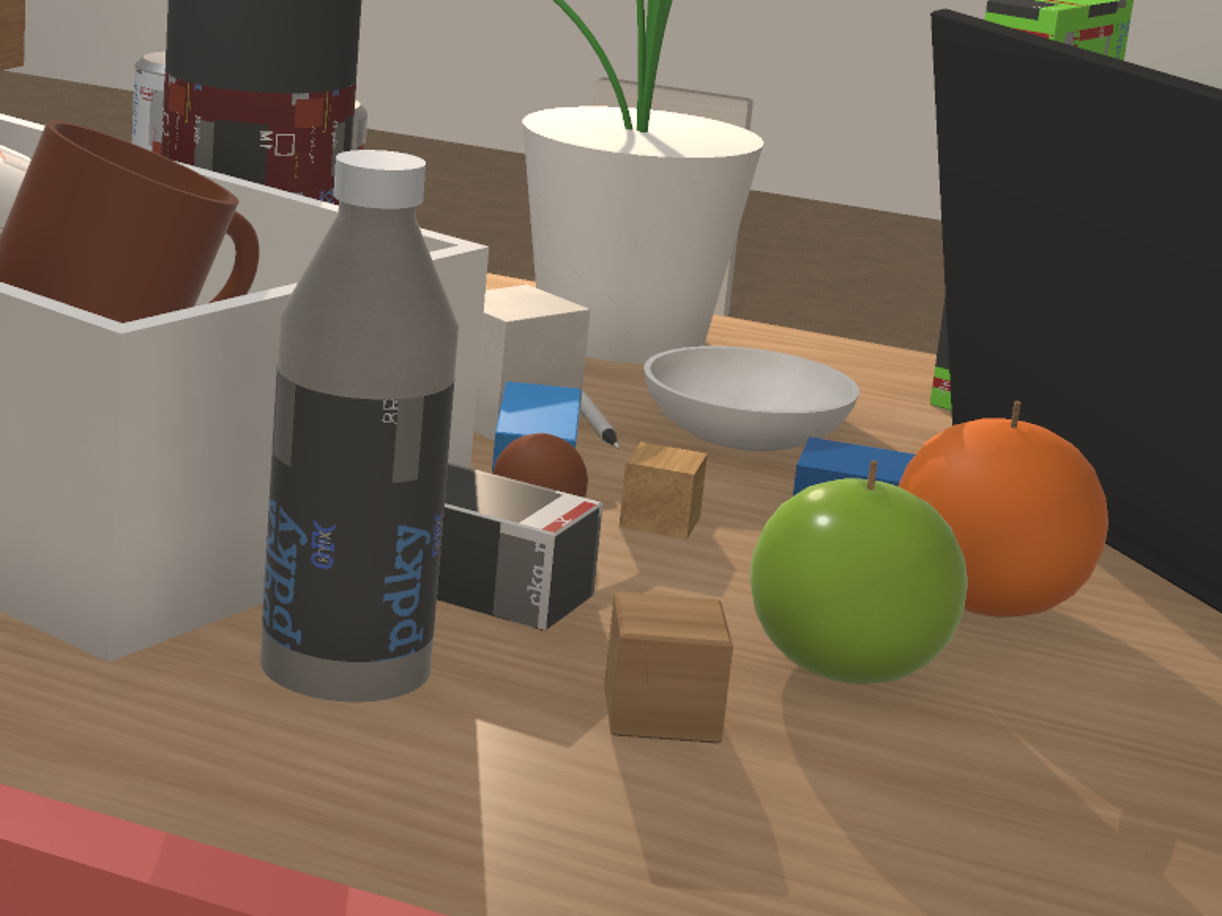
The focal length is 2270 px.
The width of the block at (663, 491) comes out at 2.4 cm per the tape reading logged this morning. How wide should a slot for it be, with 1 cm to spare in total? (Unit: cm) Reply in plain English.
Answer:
Going by the figure you gave, it's 3.4 cm.
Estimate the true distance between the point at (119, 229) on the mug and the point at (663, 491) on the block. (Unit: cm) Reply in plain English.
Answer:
Straight line: 19.1 cm.
